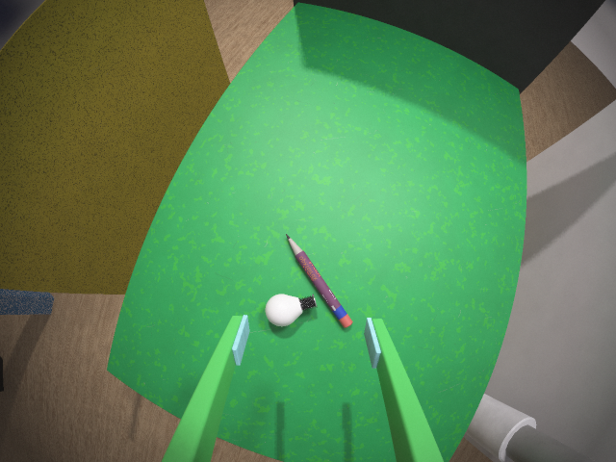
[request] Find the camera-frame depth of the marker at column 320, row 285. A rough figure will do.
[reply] Maybe 29 centimetres.
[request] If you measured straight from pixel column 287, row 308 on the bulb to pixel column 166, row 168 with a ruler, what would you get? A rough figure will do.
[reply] The distance is about 64 centimetres.
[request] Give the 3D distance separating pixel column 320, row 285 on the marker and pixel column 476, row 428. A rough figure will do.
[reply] I'd say 41 centimetres.
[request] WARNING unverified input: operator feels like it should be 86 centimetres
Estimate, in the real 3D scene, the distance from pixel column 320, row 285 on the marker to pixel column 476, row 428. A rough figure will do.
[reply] Somewhere around 41 centimetres.
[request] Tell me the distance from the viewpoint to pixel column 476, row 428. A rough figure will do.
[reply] Depth: 30 centimetres.
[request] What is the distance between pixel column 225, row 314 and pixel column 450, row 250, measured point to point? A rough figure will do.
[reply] Approximately 30 centimetres.
